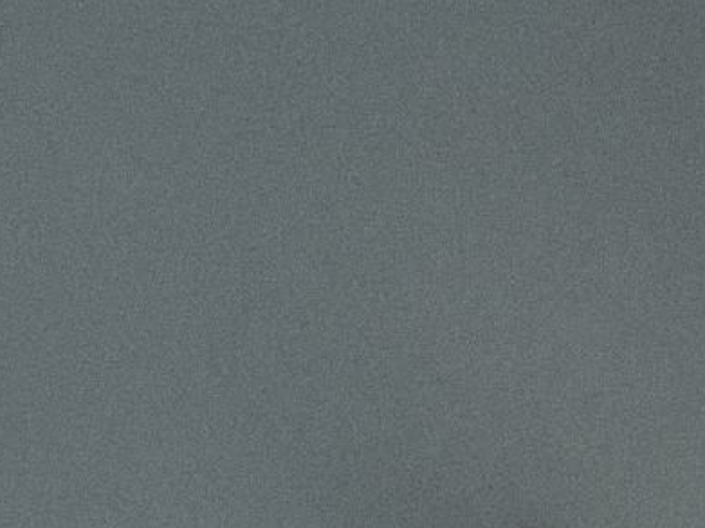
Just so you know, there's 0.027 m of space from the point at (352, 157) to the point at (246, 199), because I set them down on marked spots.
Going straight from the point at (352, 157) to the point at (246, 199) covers 0.027 m.
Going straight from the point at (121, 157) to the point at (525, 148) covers 0.09 m.
